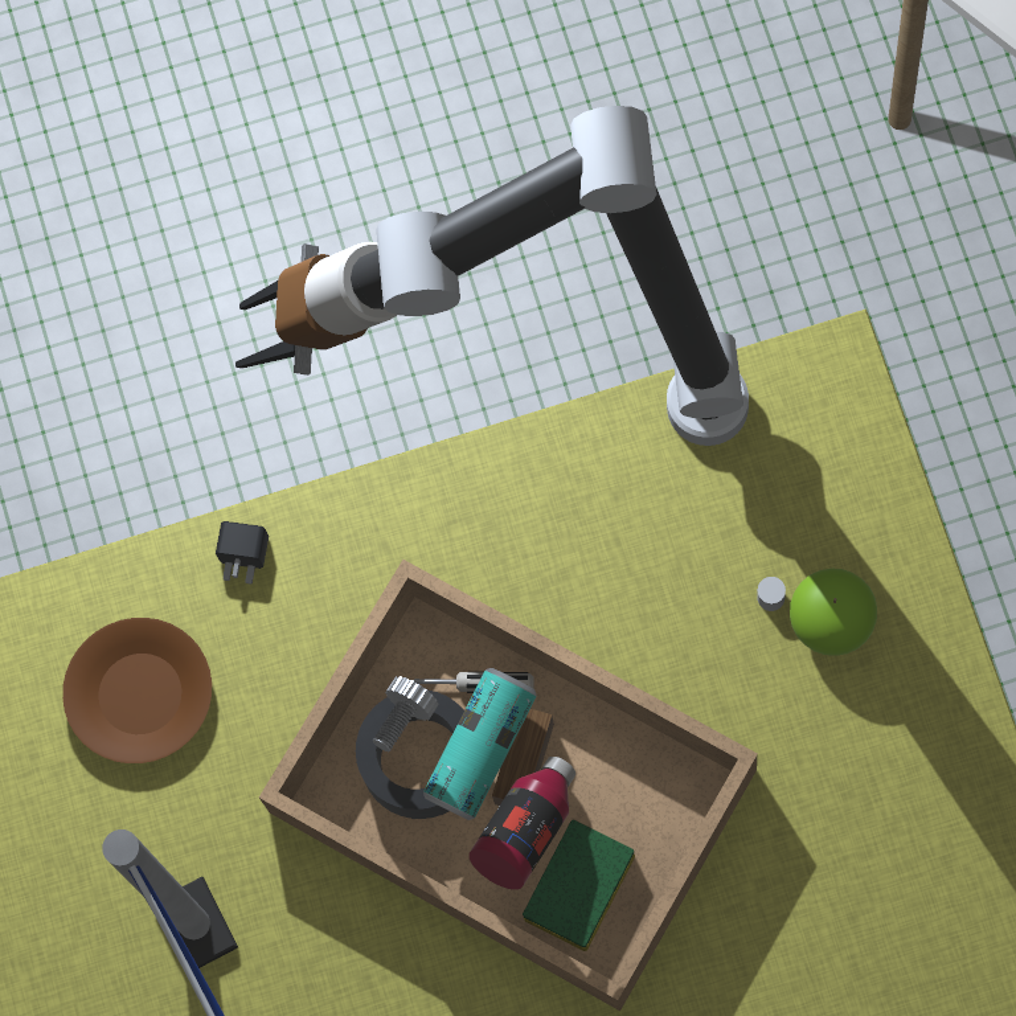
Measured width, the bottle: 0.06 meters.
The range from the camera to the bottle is 3.21 meters.
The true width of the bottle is 0.06 meters.
